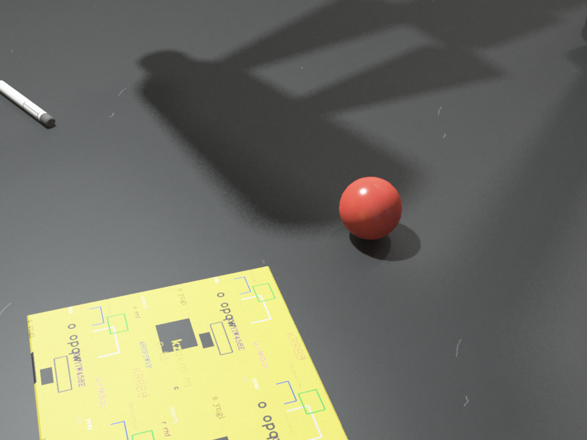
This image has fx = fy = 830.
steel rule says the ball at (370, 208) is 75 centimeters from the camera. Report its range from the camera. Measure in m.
The camera is 0.75 m from the ball at (370, 208).

